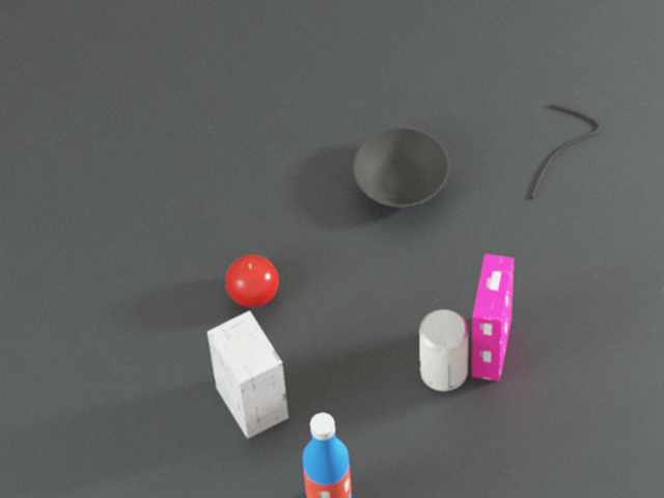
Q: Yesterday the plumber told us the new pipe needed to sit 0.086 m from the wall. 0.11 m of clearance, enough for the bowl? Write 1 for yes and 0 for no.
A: 0
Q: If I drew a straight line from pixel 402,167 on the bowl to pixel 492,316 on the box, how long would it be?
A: 0.41 m
